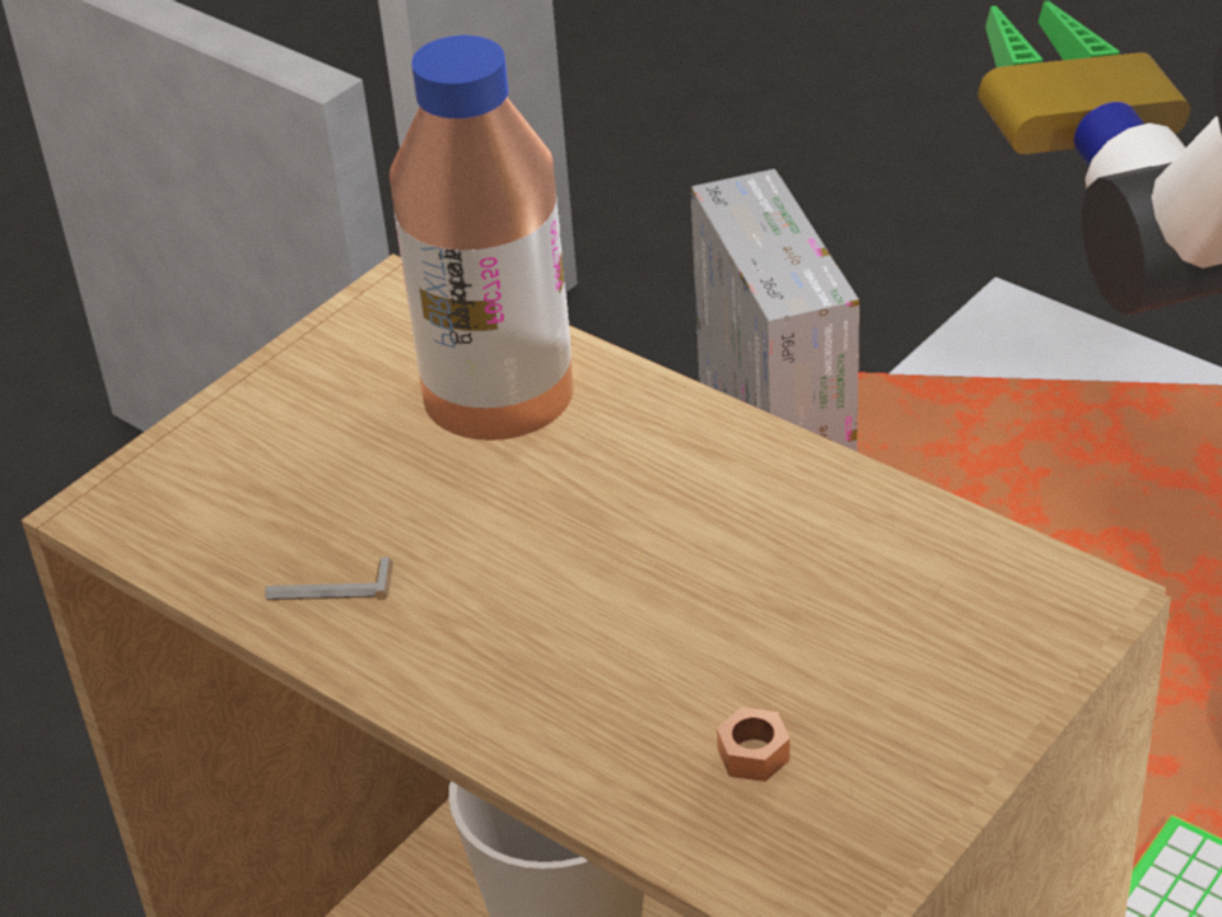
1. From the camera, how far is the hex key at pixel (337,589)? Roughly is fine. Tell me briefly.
Roughly 73 centimeters.
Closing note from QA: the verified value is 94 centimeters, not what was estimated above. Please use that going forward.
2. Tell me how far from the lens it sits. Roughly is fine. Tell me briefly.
94 centimeters, as you mentioned.
